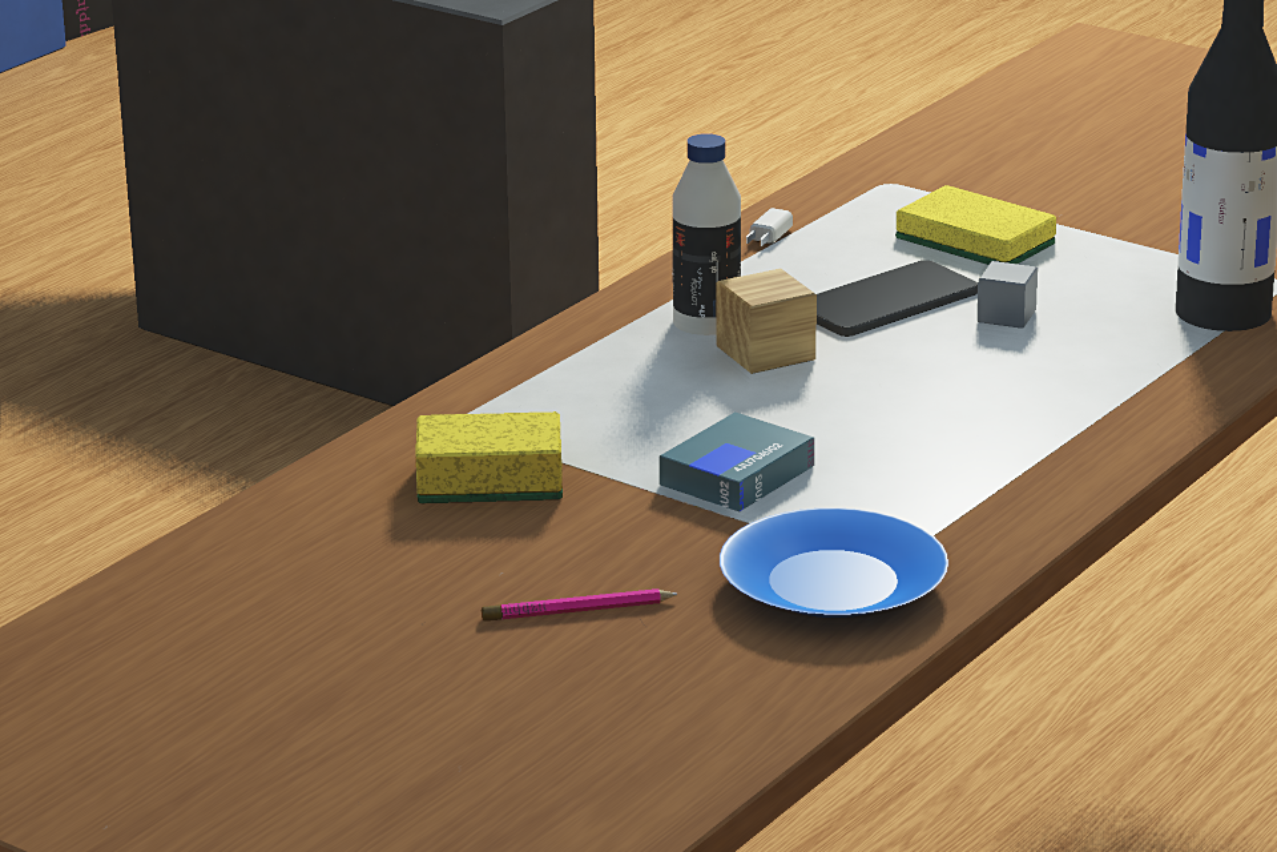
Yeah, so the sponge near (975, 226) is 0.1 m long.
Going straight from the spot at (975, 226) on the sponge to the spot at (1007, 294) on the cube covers 0.12 m.
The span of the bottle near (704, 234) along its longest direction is 0.13 m.
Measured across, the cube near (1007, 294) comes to 0.04 m.
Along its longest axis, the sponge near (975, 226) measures 0.1 m.
